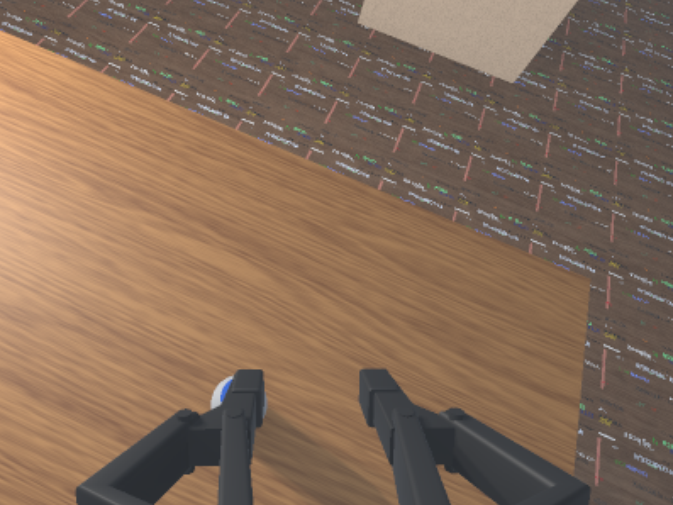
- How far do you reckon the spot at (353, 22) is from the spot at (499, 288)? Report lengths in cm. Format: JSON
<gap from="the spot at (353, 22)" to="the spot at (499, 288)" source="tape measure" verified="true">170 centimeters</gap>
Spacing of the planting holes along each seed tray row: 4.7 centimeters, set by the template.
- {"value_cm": 170}
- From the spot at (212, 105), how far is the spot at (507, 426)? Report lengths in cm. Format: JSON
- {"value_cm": 138.4}
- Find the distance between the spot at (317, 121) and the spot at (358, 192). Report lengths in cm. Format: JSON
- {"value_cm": 110.7}
